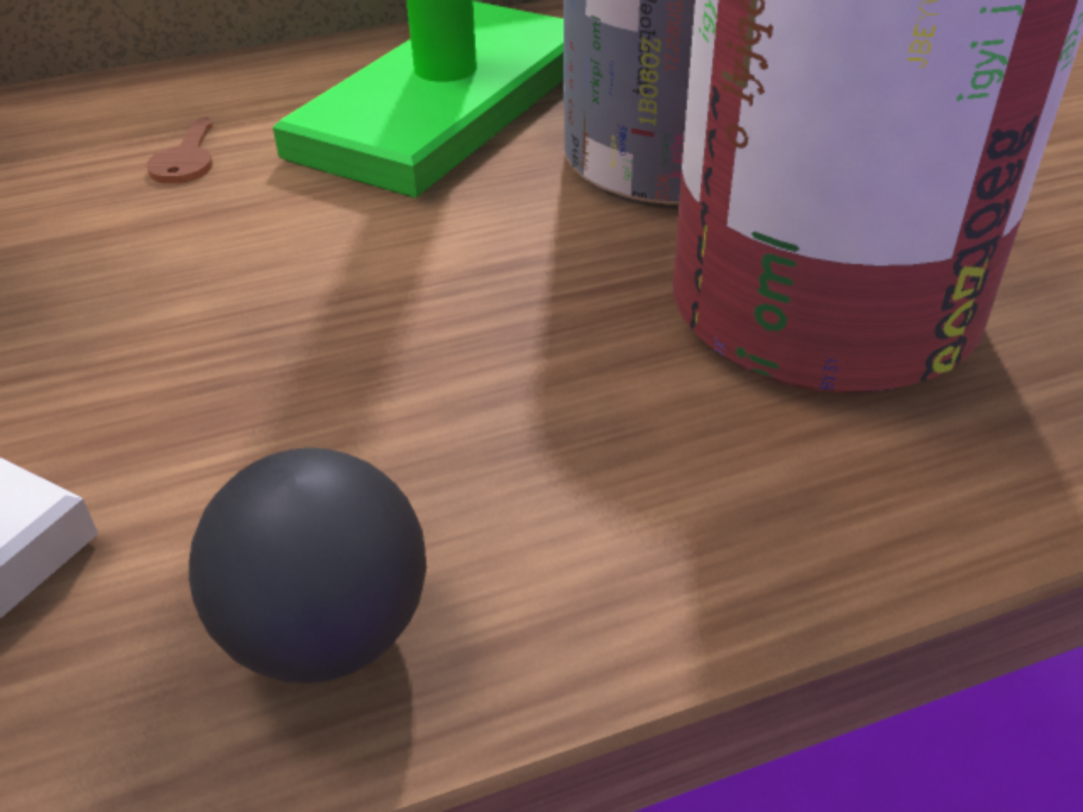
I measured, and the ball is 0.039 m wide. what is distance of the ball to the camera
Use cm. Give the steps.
Real size ≈ 3.9 cm (from the question)
Endpoints: (190, 565), (425, 565)
Apparent size = 425 - 190 = 235 px
Focal length ≈ 1040 px
Depth = focal length · real size / apparent size = 1040 · 3.9 / 235 = 17.3 cm
